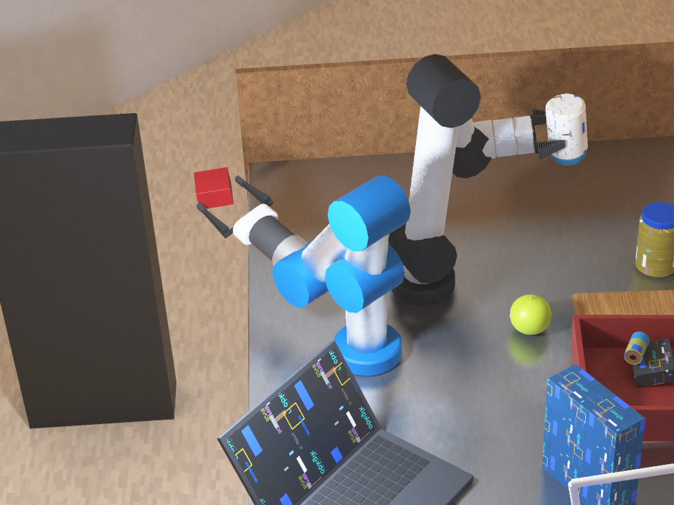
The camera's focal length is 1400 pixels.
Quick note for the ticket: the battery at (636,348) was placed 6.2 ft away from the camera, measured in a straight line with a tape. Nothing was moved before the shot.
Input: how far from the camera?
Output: 6.2 ft
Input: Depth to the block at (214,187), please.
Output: ~6.8 ft
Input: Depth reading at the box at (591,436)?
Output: ~5.5 ft
